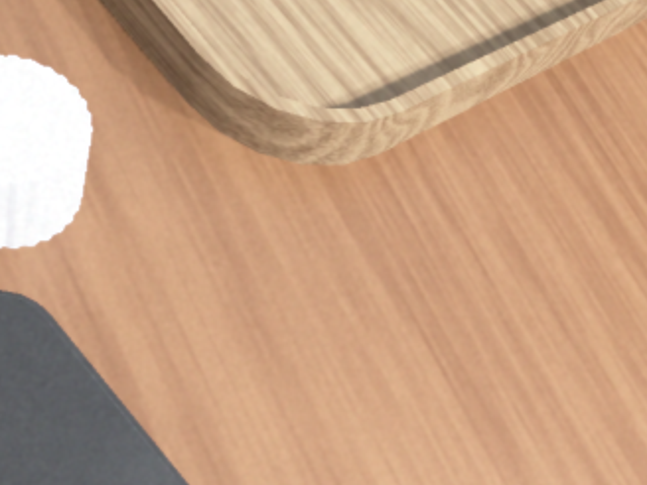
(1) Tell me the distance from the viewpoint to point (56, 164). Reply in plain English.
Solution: It's 20.2 cm away.
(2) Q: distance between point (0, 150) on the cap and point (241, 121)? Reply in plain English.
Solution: roughly 5.7 cm
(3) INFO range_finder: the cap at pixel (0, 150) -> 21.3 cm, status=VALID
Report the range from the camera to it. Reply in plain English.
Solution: That's 21.3 cm.
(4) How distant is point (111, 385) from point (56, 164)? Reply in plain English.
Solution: It comes to 4.5 cm.
